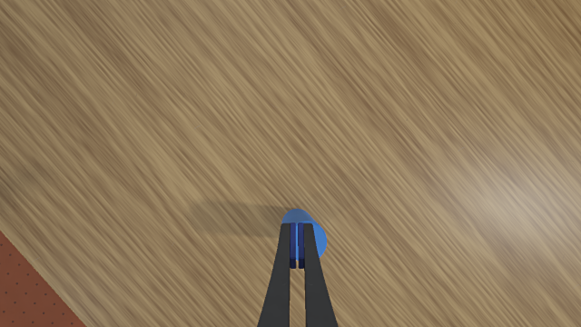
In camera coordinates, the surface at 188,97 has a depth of 0.267 m.
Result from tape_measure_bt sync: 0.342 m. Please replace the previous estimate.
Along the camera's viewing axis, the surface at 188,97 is 0.342 m out.
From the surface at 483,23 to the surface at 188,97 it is 0.393 m.
